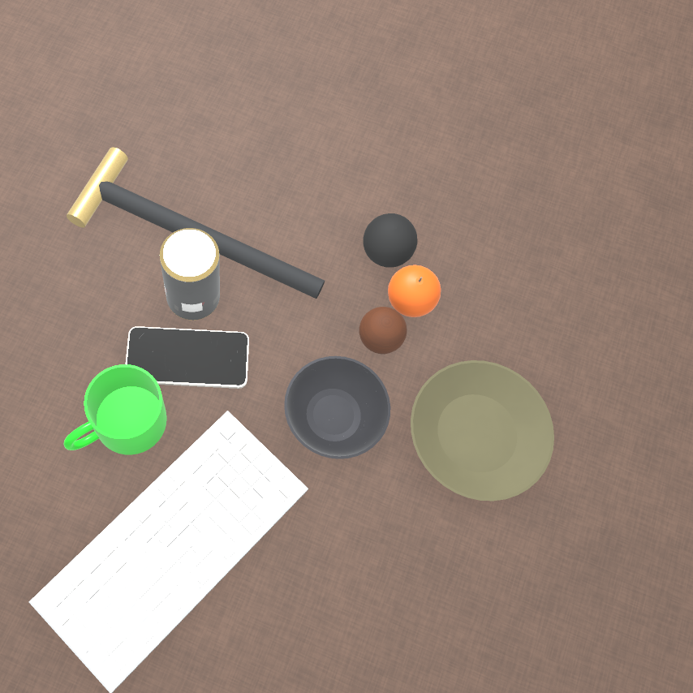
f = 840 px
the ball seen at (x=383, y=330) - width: 2.2 inches
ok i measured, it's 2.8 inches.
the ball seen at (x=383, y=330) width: 2.8 inches
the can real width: 3.2 inches
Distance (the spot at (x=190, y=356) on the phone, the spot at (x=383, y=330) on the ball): 11.8 inches
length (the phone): 7.4 inches
